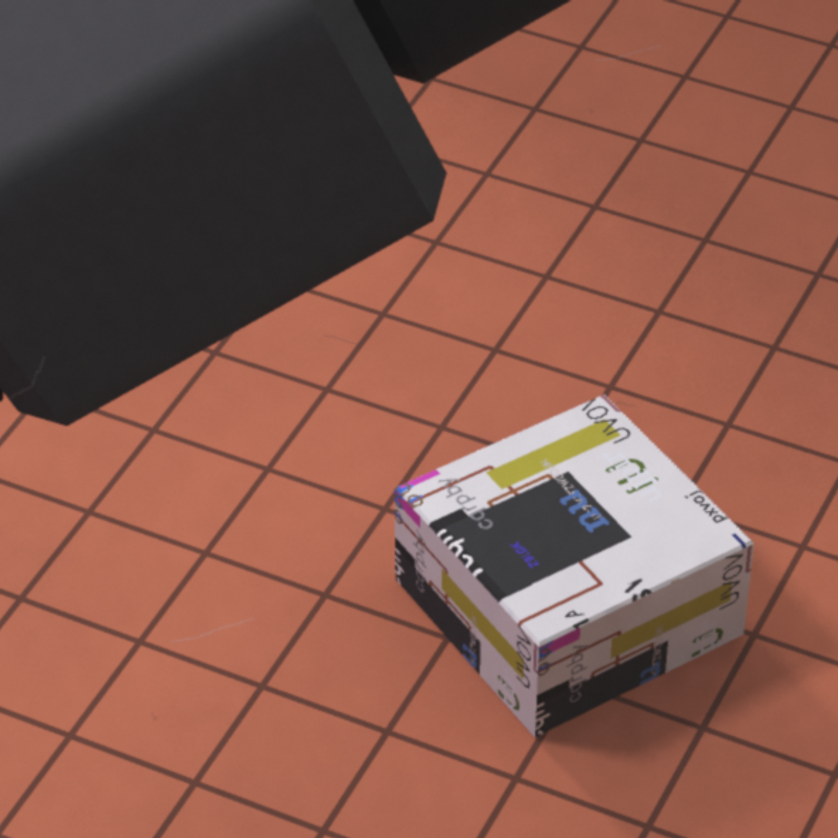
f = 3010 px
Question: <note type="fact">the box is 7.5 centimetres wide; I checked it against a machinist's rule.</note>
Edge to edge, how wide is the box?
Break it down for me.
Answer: True size = 7.5 cm (from the question)
No estimate is needed, so the answer is 7.5 cm.
